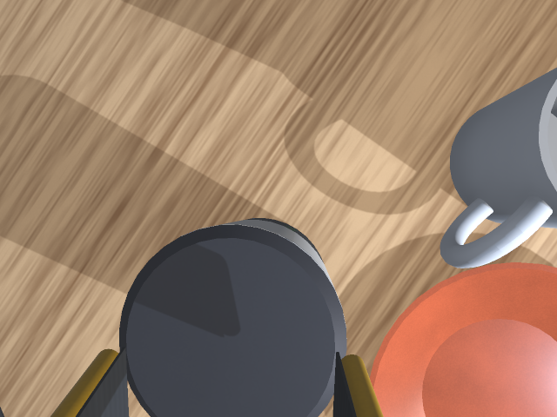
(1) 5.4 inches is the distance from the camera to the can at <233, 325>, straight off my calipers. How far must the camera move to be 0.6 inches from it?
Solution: 4.8 inches
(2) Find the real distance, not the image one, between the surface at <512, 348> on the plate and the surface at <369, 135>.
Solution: 5.4 inches
